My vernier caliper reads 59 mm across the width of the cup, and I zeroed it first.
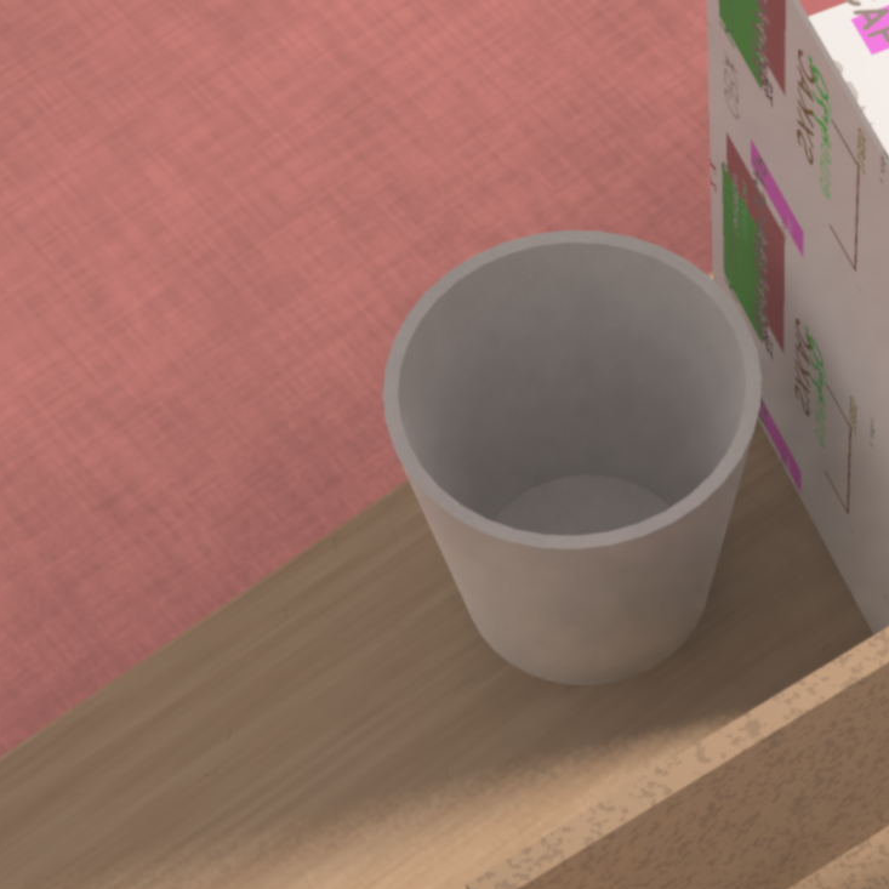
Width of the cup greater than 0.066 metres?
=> No
